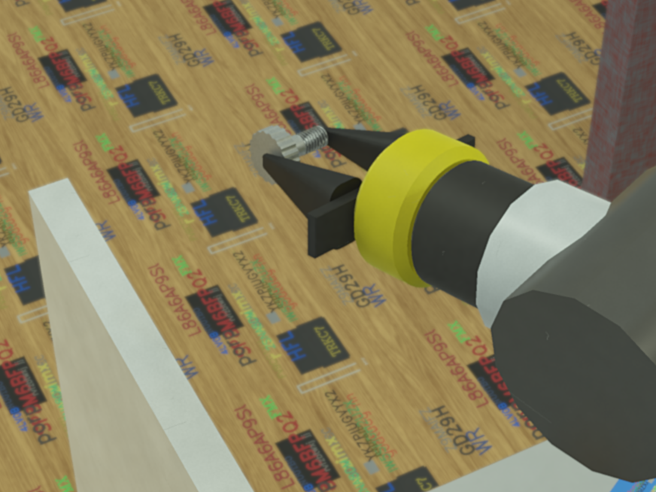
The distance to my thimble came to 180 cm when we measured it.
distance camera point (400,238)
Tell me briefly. It's 83 cm away.
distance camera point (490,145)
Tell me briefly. Looks like 275.7 cm.
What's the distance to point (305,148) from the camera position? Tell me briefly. Approximately 91.3 cm.
